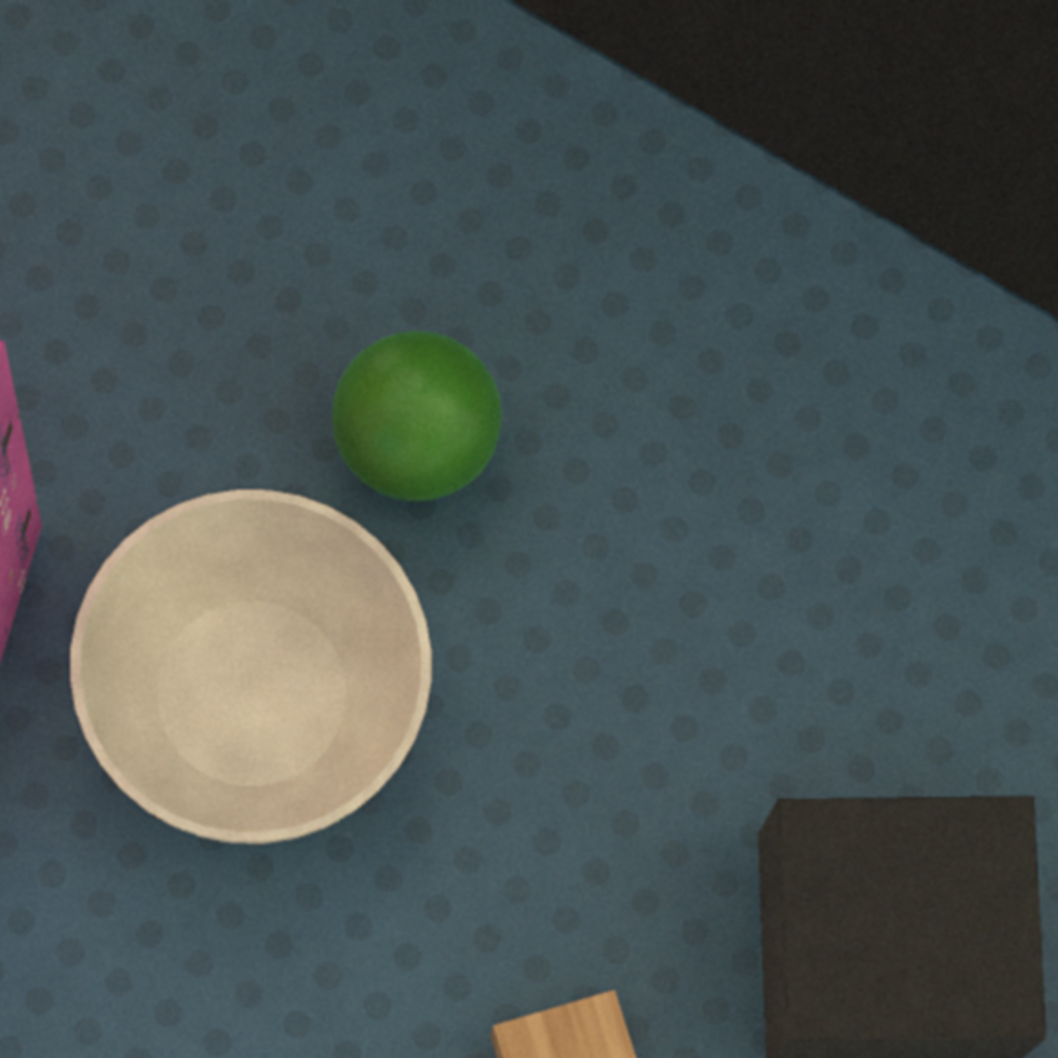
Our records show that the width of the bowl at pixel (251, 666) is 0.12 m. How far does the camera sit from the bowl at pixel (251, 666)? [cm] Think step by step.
True size ≈ 12.0 cm (from the question)
Edges: (71, 666), (429, 666)
Size in pixels = 429 - 71 = 358 px
Focal length ≈ 4420 px
Distance = focal length * true size / size in pixels = 4420 * 12.0 / 358 = 148.2 cm
